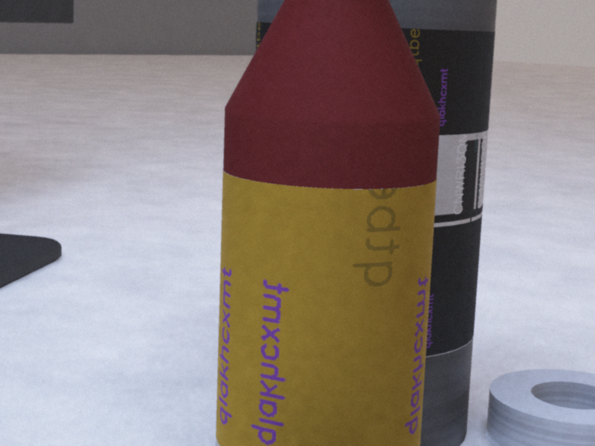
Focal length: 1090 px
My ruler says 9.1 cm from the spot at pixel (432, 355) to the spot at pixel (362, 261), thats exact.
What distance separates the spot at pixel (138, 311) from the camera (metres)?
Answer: 0.537 metres.
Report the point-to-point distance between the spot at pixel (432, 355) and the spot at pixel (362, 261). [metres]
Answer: 0.091 metres.
